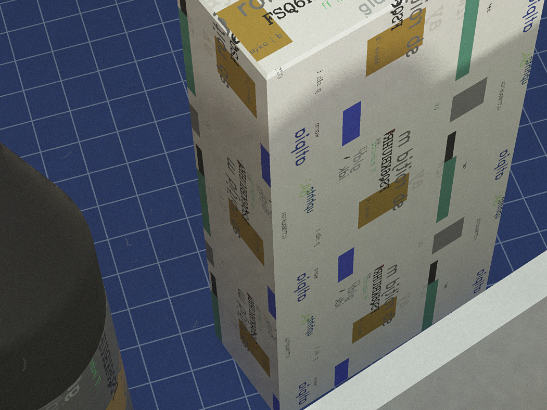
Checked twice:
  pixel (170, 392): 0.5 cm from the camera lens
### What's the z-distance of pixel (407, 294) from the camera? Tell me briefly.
Around 0.478 metres.

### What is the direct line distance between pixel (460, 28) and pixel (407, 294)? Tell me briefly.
Around 0.127 metres, point to point.

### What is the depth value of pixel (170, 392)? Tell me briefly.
It looks closer to 0.5 metres, so I'd double-check that 0.5 cm.

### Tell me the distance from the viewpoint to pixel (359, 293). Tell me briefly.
0.454 metres, roughly.

